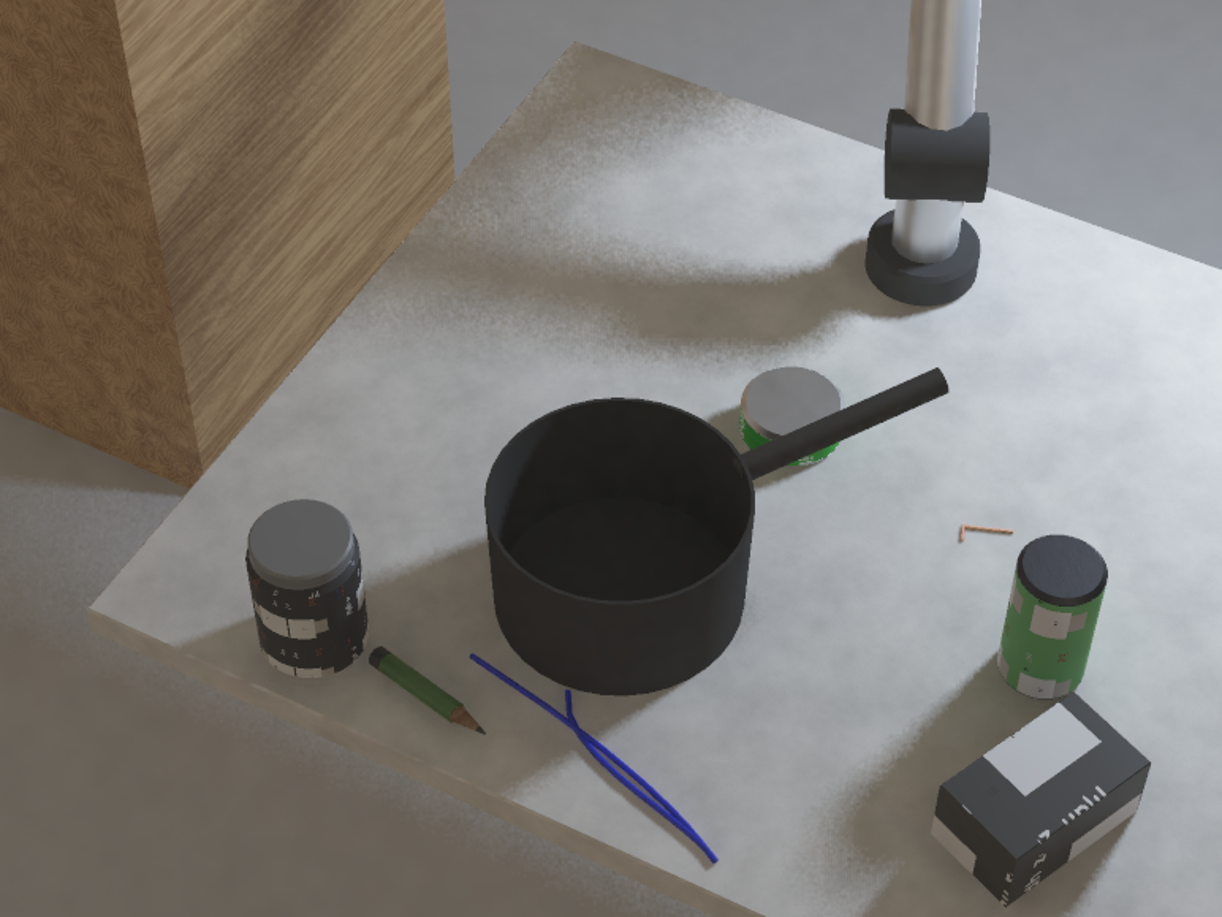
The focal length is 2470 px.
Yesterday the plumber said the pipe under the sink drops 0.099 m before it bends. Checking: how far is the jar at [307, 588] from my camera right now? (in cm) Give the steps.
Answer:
True size ≈ 13.5 cm
Opposite edges: (293, 501), (322, 675)
Size in the image = √((322 - 293)² + (675 - 501)²) = 176 px
Distance = focal length · true size / size in the image = 2470 · 13.5 / 176 = 189.5 cm
